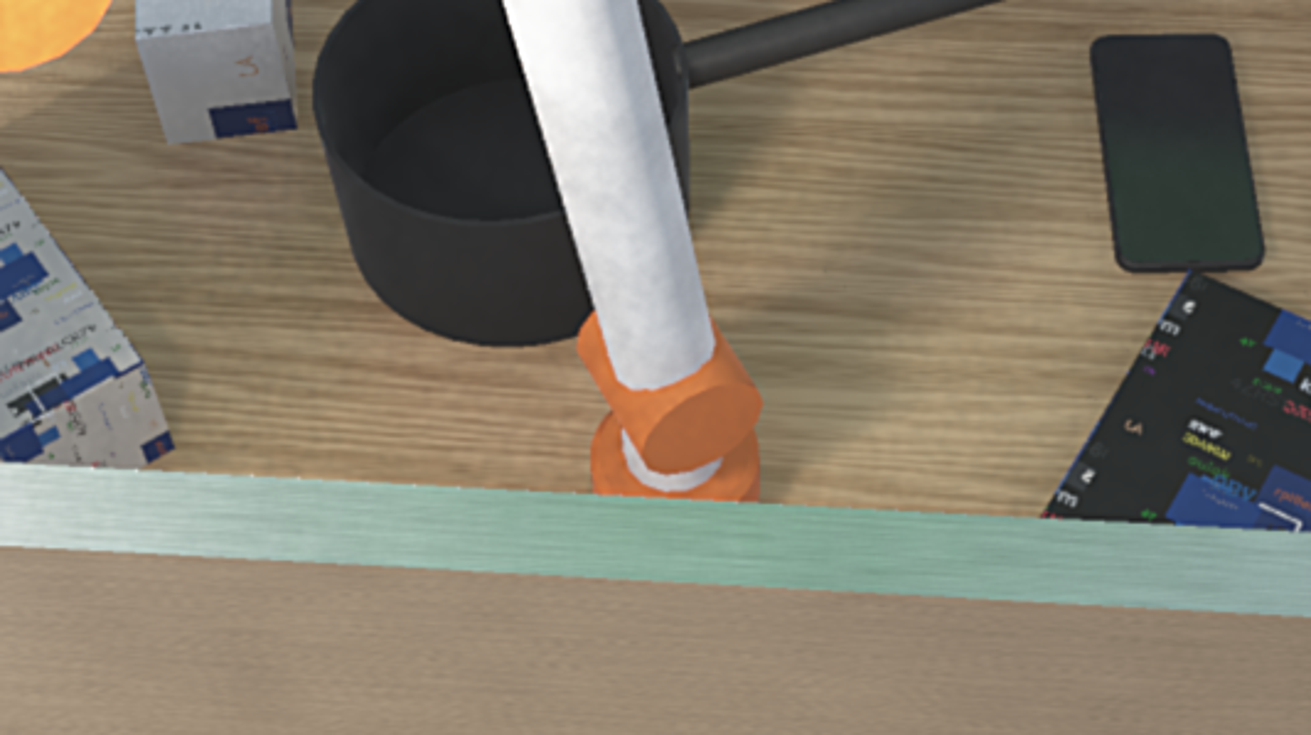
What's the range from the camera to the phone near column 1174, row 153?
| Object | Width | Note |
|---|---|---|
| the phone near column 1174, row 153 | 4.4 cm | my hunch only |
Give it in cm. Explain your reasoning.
Real span ≈ 7.2 cm
Edge pixels: (1102, 162), (1246, 144)
Apparent span = sqrt((1246 - 1102)^2 + (162 - 144)^2) = 145 px
Focal length ≈ 2540 px
Distance from the camera = focal length * real span / apparent span = 2540 * 7.2 / 145 = 126.1 cm
